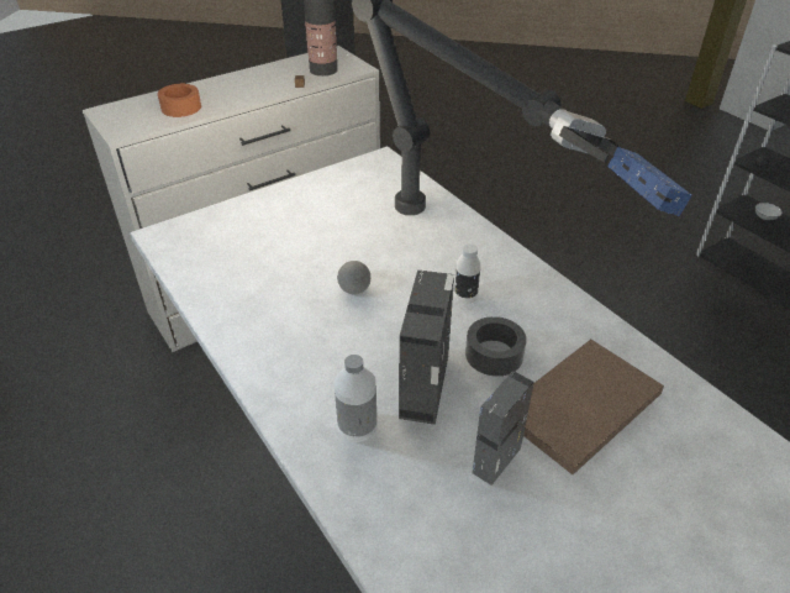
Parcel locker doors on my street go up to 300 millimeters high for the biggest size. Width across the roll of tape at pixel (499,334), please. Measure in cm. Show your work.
Distance ≈ 125.4 cm
Opposite edges: (466, 340), (523, 352)
Size in pixels = √((523 - 466)² + (352 - 340)²) = 58 px
Focal length ≈ 680 px
Physical size = distance · size in pixels / focal length = 125.4 · 58 / 680 = 10.7 cm
